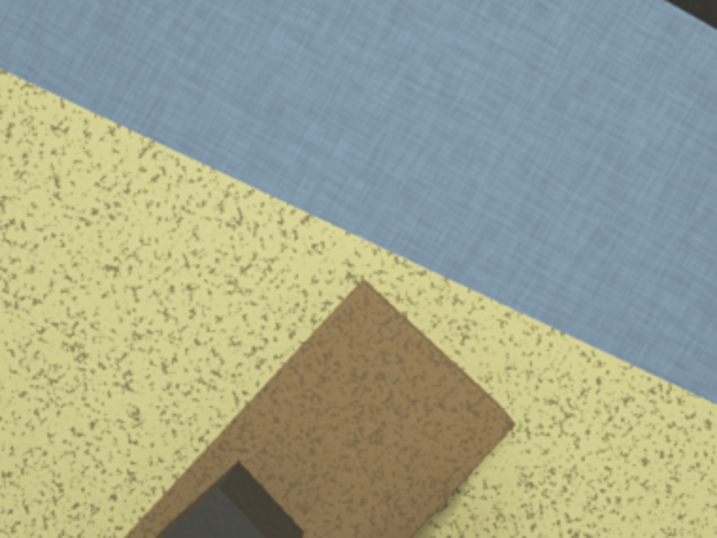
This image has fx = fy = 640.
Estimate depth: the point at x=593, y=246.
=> Around 30 cm.
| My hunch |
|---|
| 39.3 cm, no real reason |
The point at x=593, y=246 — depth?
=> Around 30 cm.
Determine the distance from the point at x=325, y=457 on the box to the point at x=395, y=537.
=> Around 4.4 cm.
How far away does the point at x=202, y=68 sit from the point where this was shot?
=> Around 30.6 cm.
